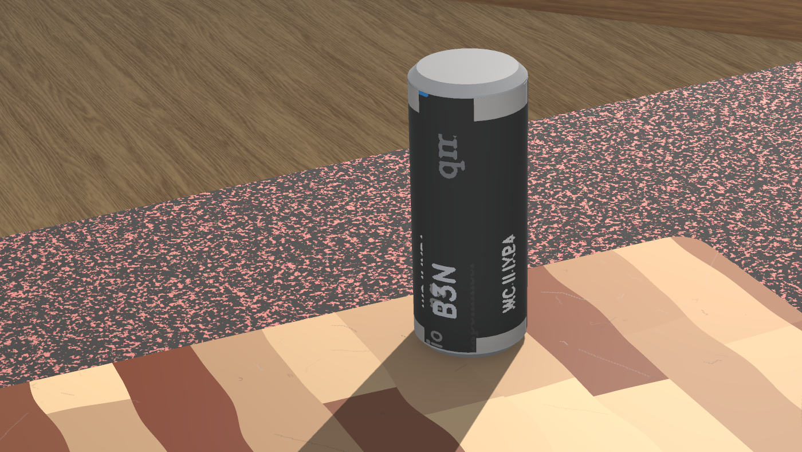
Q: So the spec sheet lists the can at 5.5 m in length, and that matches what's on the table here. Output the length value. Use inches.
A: About 5.5 in, going by the photo. Is 5.5 m a typo?
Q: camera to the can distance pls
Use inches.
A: 31.6 in.
